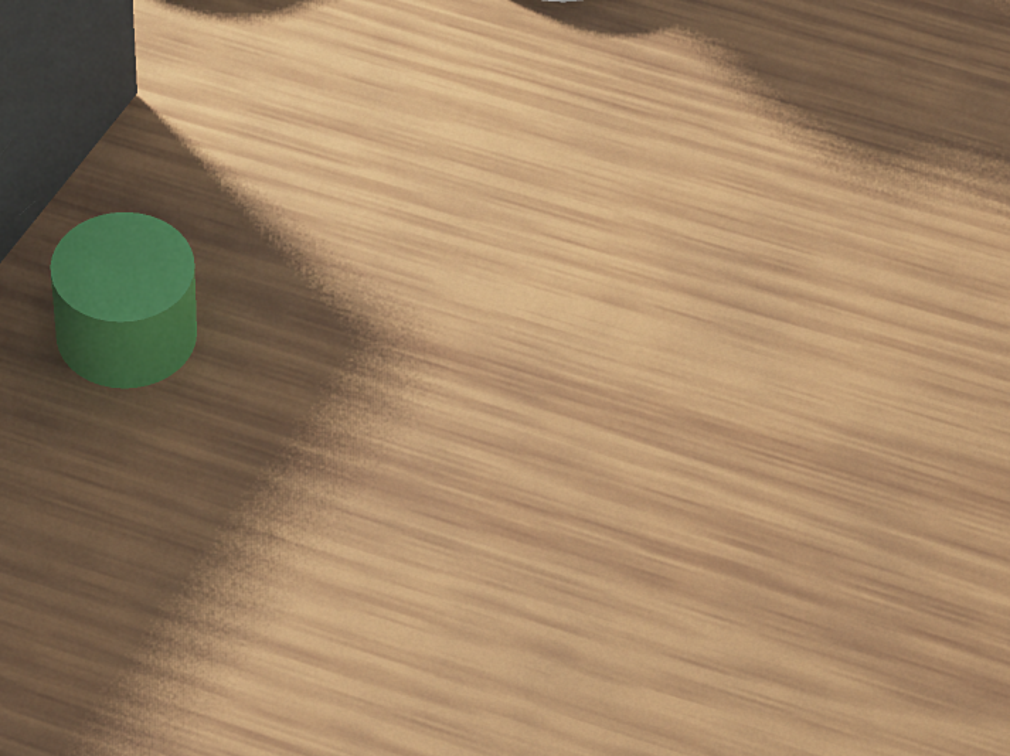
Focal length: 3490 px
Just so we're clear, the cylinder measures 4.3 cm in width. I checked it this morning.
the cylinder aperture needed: 4.3 cm
